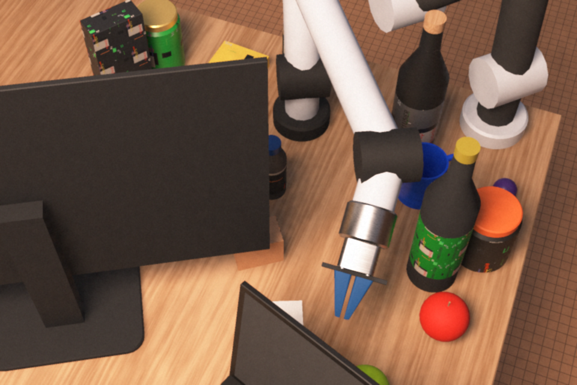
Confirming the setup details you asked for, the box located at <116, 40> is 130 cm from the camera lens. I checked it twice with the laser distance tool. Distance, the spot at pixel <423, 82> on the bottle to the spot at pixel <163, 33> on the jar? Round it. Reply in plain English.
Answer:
I get 45 cm.
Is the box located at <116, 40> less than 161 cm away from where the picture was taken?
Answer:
Yes.
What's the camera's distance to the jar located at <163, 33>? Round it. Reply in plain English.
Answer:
That's 138 cm.
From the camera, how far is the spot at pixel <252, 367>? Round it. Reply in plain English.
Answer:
It's 108 cm away.
